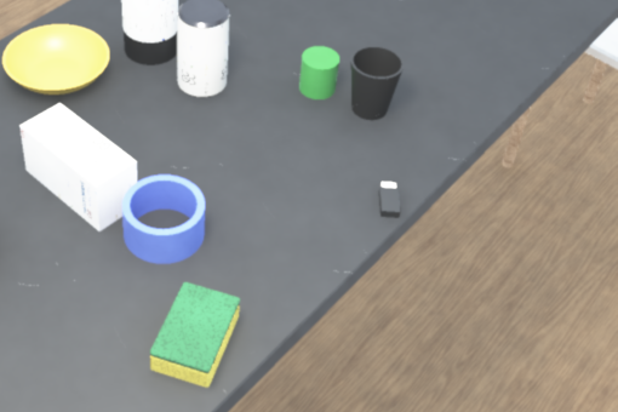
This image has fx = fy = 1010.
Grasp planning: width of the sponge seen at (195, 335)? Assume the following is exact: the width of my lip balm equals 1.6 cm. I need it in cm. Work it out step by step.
Distance ≈ 103.3 cm
Edges: (165, 321), (224, 346)
Span in pixels = √((224 − 165)² + (346 − 321)²) = 64 px
Actual span = distance × span in pixels ÷ focal length = 103.3 × 64 ÷ 1010 = 6.5 cm
